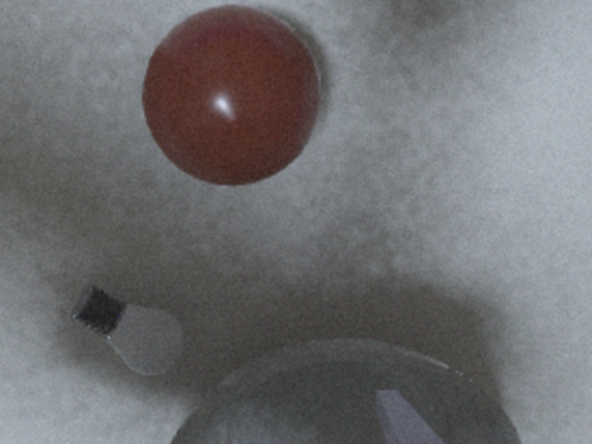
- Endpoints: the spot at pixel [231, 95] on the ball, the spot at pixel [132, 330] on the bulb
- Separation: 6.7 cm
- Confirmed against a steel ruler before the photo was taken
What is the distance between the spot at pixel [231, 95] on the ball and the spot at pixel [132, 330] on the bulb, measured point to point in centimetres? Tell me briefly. It's 6.7 cm, as stated.
